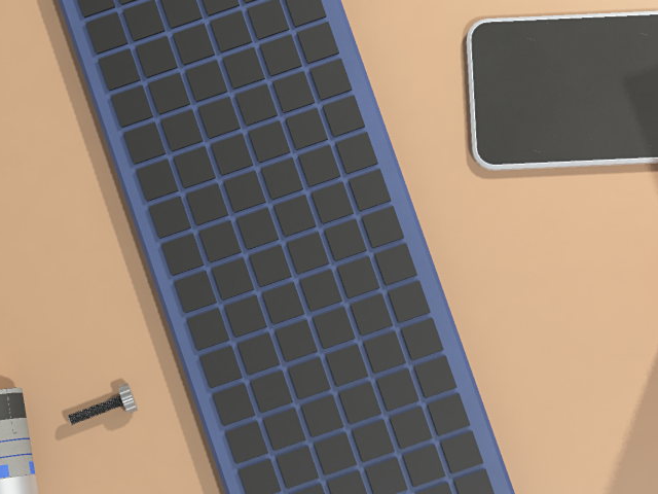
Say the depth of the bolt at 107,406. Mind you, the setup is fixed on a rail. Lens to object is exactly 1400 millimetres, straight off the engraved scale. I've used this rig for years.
The stated value is 1400 millimetres.
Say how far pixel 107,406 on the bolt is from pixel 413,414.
Straight line: 171 millimetres.
